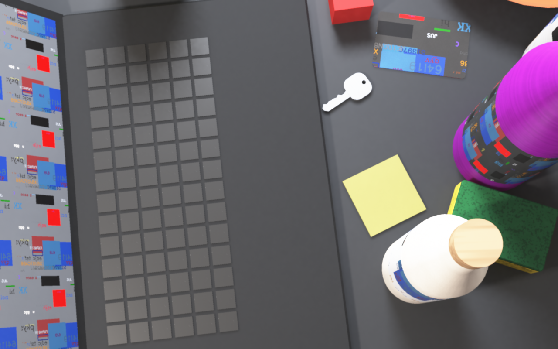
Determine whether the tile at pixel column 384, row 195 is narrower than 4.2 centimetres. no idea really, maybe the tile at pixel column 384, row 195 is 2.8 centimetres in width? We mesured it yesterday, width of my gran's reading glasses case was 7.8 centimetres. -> No.
